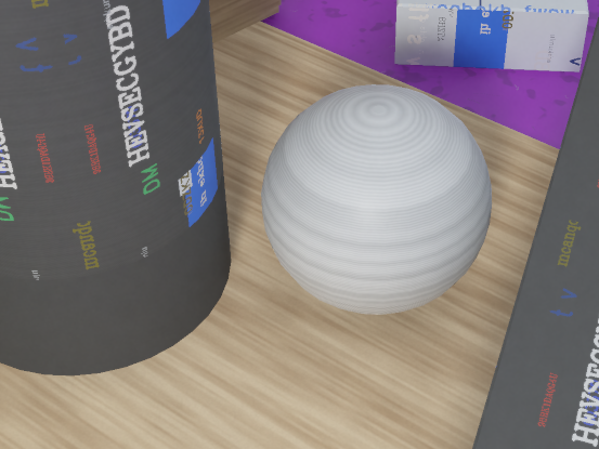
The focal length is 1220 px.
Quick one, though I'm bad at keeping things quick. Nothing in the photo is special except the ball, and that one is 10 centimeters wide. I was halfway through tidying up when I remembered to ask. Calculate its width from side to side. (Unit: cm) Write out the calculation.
Real size = 10.0 cm (from the question)
There's nothing to calculate: the width is 10.0 cm.
